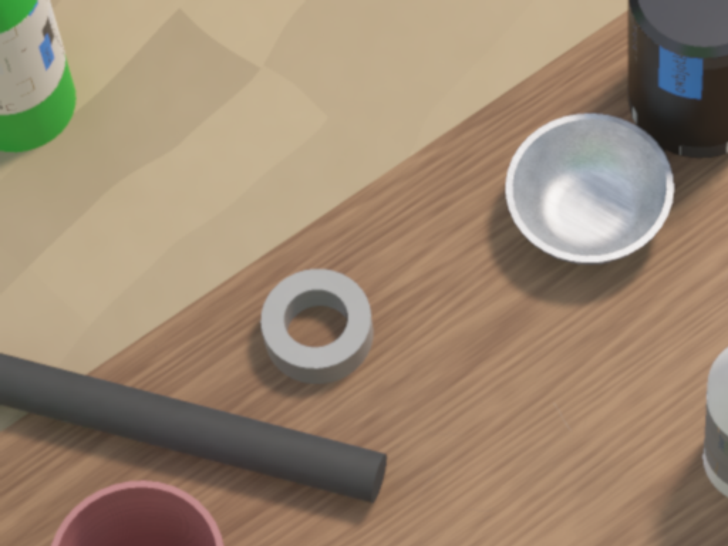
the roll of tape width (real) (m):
0.05
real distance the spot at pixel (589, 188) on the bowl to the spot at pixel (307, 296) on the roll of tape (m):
0.15
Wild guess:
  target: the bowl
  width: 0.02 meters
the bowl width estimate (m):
0.08
